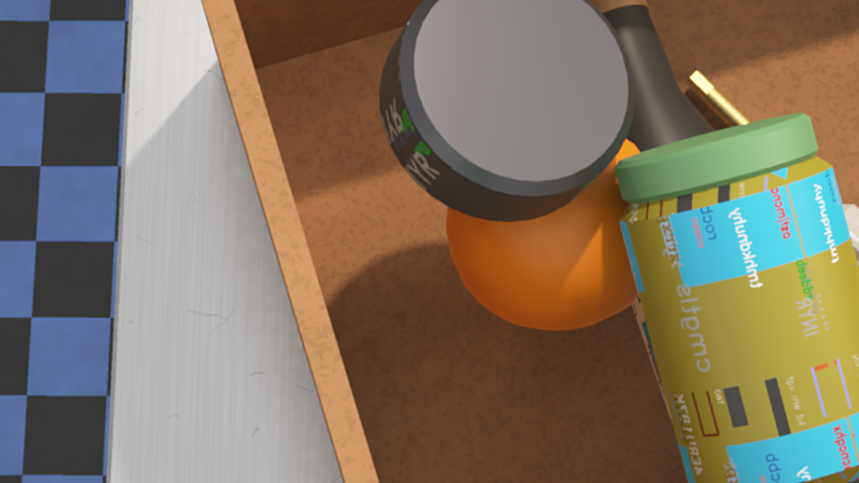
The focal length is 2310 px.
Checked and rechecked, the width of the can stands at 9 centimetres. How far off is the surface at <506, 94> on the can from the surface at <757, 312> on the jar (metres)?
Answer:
0.114 metres
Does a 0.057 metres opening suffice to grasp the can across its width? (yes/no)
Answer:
no
